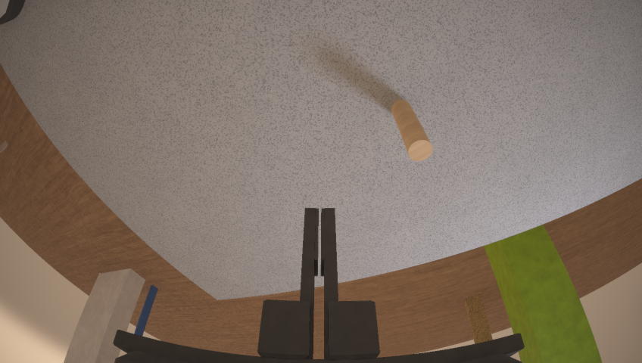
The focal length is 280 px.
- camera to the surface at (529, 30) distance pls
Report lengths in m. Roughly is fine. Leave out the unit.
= 0.17
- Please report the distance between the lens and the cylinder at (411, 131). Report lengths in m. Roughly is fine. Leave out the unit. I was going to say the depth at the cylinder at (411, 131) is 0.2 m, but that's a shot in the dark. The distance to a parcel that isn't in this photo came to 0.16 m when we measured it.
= 0.19
